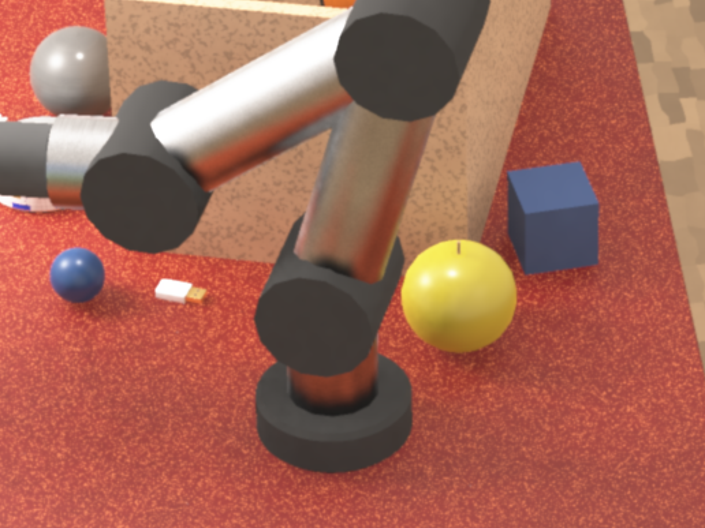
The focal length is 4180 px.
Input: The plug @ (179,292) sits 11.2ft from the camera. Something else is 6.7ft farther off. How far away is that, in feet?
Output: 17.9ft.
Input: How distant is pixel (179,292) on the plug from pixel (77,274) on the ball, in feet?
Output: 0.3ft.
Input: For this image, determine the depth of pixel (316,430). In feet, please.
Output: 10.5ft.
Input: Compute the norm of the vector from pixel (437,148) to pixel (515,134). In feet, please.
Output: 0.8ft.
